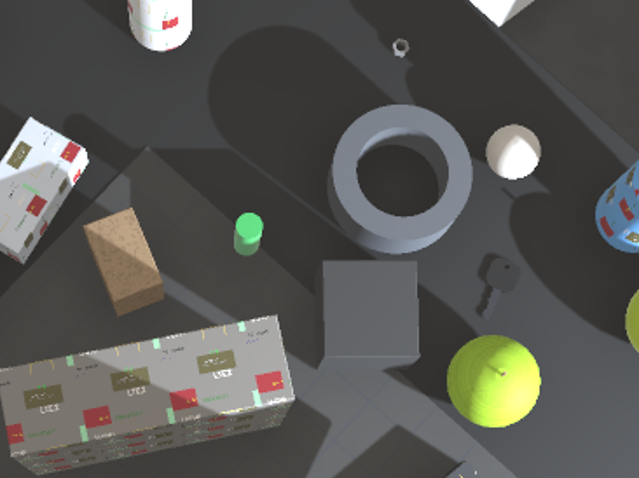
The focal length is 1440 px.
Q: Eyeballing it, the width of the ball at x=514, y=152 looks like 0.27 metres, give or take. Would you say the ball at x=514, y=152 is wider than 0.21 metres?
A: No
